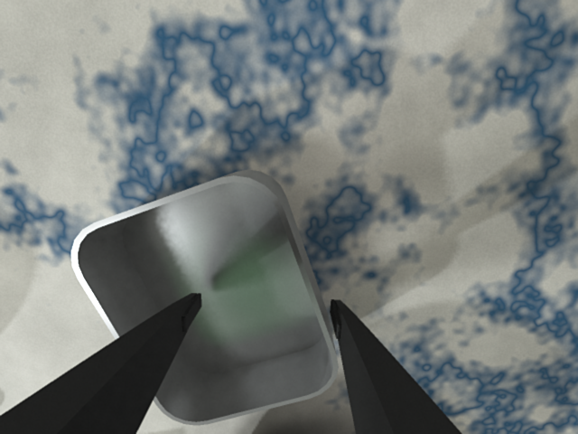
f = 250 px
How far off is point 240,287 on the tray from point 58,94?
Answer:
121mm
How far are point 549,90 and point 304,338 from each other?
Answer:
162mm
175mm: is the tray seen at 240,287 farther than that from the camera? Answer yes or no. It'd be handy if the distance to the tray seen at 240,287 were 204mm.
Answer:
no
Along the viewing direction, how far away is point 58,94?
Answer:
110mm
